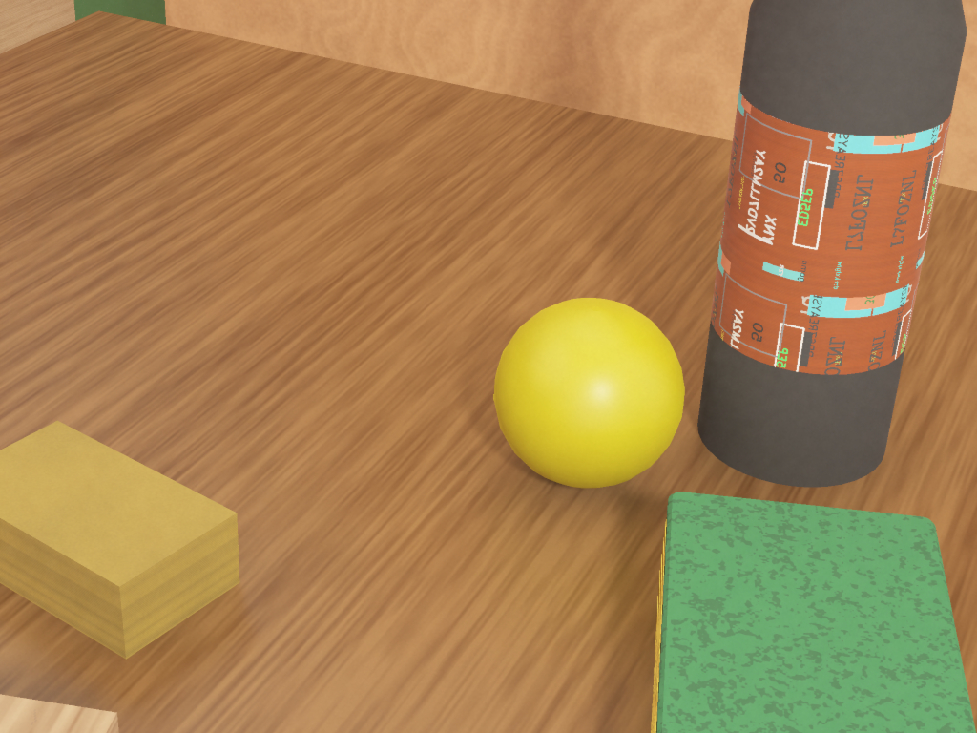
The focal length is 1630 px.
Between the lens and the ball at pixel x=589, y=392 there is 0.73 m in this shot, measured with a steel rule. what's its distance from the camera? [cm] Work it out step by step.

Depth = 73.0 cm (given)
There's nothing to calculate: the depth is 73.0 cm.
